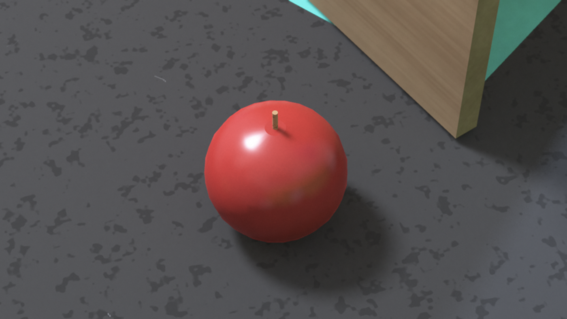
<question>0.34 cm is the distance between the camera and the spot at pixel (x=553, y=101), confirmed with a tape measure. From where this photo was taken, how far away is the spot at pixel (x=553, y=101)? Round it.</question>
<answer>That 0.34 cm doesn't fit this picture. I'd estimate 61 cm.</answer>
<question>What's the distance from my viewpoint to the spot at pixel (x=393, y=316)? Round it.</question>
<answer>I'd say 52 cm.</answer>
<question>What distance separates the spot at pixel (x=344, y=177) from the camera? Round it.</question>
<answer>The spot at pixel (x=344, y=177) sits about 53 cm away.</answer>
